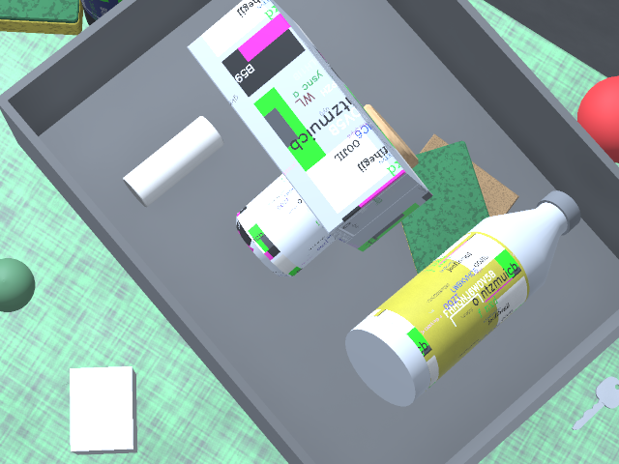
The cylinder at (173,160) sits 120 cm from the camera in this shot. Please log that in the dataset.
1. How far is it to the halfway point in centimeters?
60 cm
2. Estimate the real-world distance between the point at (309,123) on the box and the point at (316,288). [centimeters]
23 cm
